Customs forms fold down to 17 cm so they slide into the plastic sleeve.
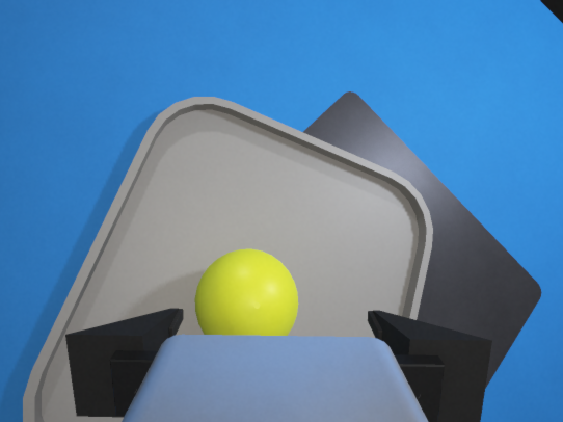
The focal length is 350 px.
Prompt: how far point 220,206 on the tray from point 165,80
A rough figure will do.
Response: approximately 12 cm

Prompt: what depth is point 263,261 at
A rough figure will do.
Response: approximately 23 cm

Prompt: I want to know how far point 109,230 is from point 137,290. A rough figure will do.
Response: approximately 5 cm

